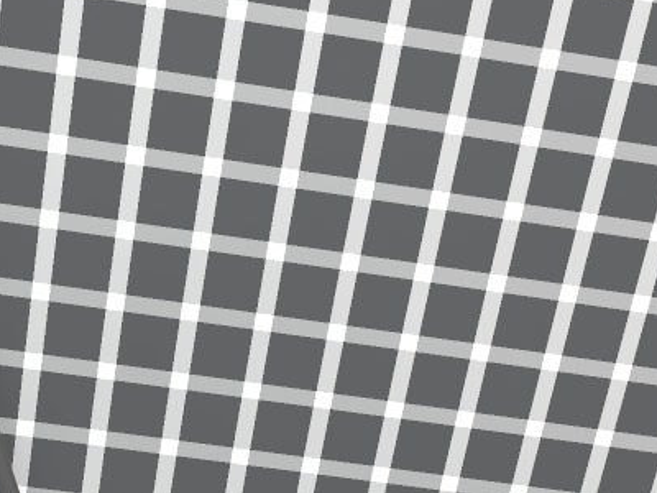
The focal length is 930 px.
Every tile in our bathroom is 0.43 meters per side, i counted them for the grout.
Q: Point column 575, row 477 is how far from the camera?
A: 0.173 meters.
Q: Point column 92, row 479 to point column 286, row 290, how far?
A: 0.048 meters.
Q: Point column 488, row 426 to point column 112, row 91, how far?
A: 0.086 meters.
